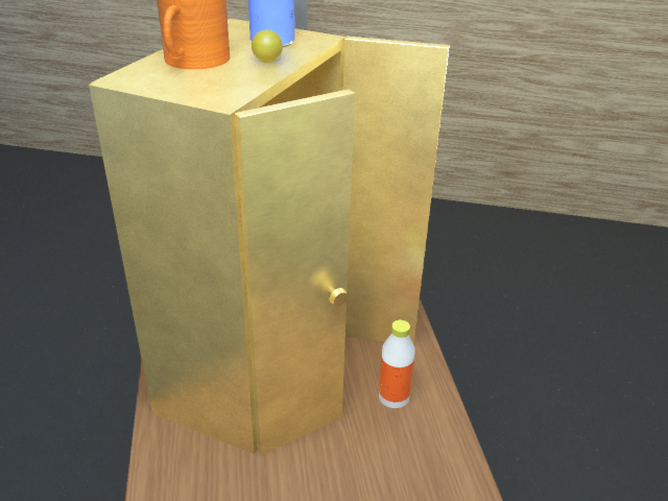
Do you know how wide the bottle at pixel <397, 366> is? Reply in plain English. Just about 5.3cm.
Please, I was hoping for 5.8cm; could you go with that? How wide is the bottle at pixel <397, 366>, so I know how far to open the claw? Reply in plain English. Somewhere near 5.3cm.
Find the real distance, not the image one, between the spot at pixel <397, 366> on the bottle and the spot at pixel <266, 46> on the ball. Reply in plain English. Around 56.8cm, point to point.
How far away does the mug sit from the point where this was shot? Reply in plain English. The camera is 87cm from the mug.
